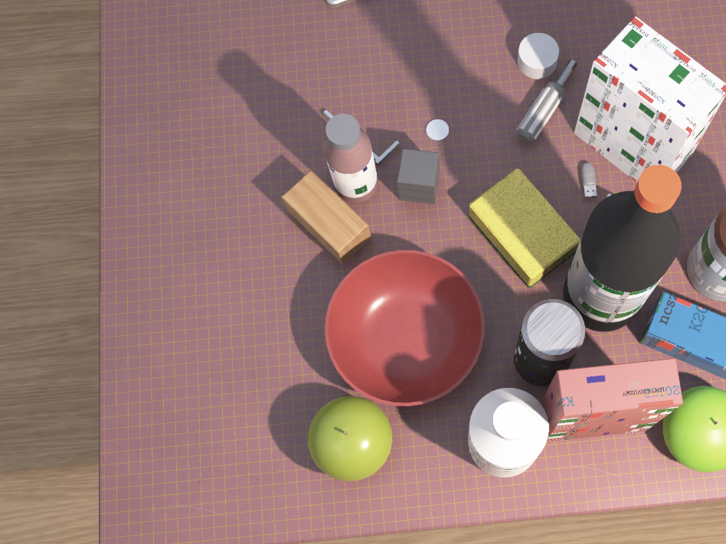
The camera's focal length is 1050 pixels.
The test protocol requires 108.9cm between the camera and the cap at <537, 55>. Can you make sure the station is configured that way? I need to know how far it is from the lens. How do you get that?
Real size ≈ 4.1 cm
Endpoints: (518, 55), (557, 55)
Apparent size = 557 - 518 = 39 px
Distance from the camera = focal length * real size / apparent size = 1050 * 4.1 / 39 = 110.4 cm
